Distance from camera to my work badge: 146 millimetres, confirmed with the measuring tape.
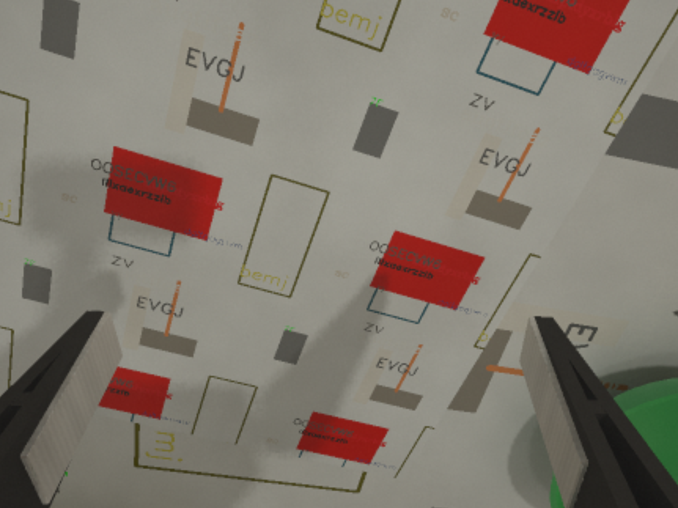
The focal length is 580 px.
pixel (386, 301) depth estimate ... 247 millimetres
